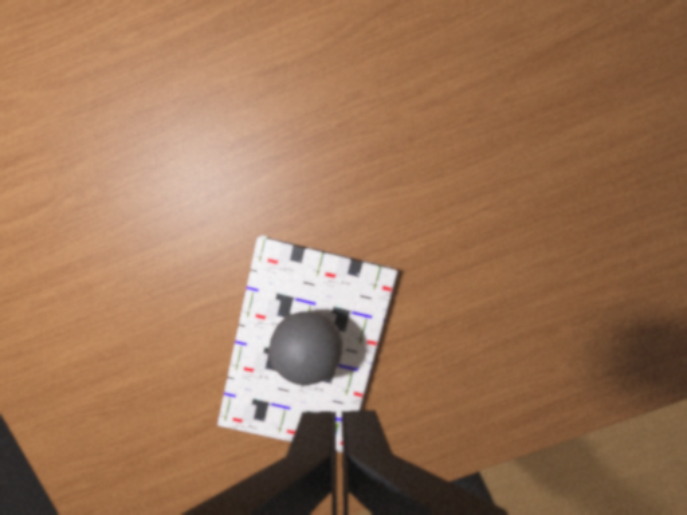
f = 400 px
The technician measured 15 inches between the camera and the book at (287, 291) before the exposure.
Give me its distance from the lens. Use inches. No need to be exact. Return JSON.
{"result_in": 15}
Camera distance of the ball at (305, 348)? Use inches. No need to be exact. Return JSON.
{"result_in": 13}
